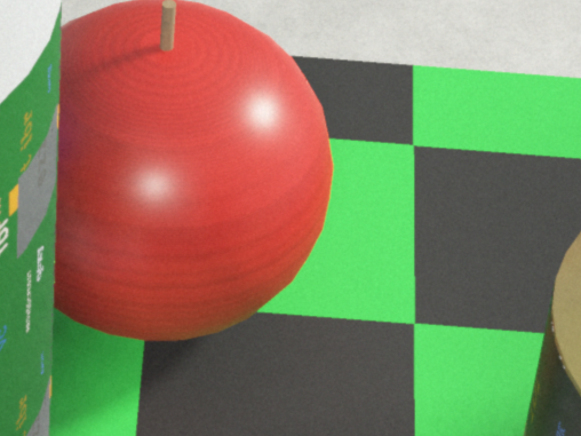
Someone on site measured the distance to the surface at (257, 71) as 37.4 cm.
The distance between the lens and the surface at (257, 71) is 37.4 cm.
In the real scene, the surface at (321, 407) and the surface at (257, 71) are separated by 4.9 cm, point to point.
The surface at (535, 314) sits 40.4 cm from the camera.
